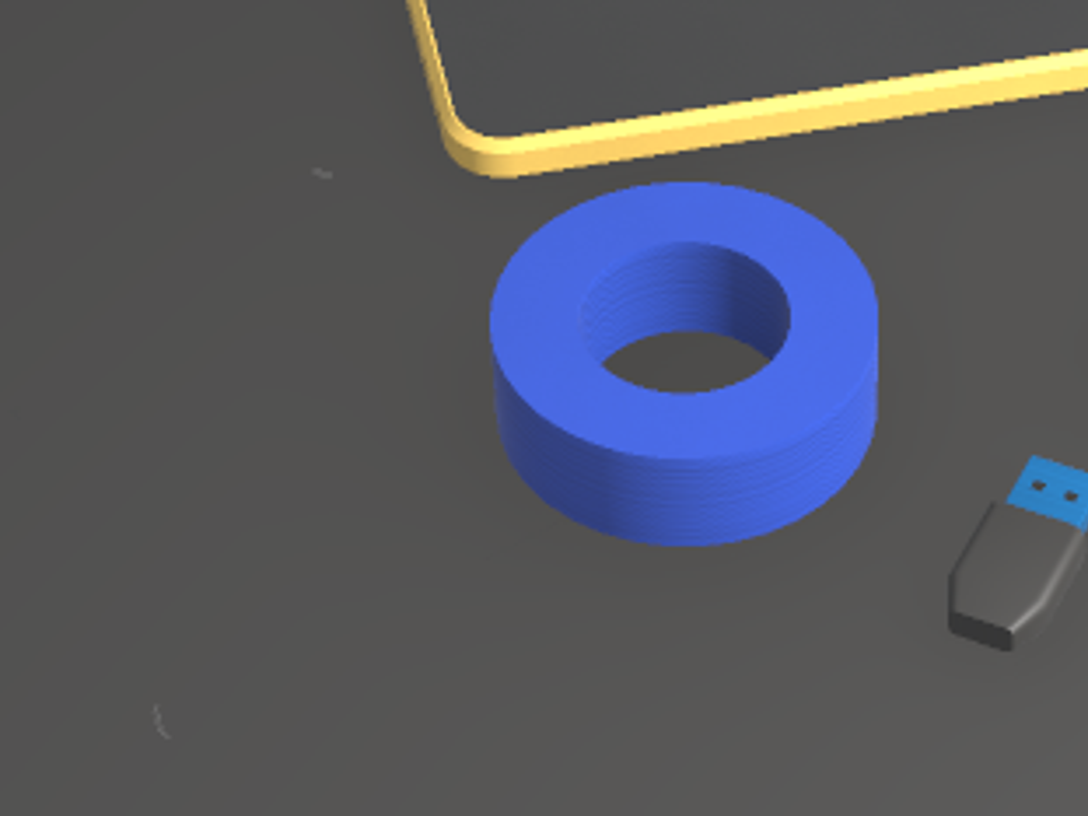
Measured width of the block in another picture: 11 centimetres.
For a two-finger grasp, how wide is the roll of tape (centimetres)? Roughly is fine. 6 centimetres
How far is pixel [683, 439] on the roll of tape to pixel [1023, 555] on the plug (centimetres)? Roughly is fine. 5 centimetres
